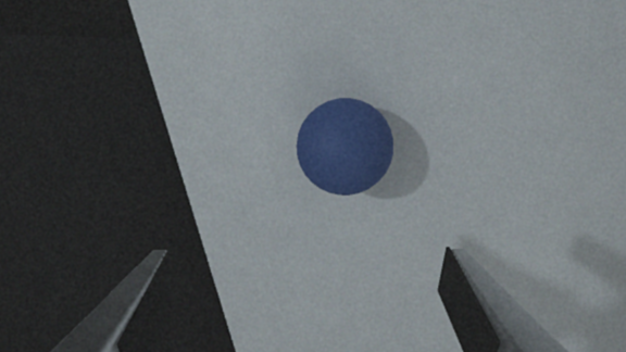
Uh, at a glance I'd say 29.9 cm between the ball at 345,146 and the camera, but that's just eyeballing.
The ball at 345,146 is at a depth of 22.5 cm.
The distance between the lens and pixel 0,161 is 52.7 cm.
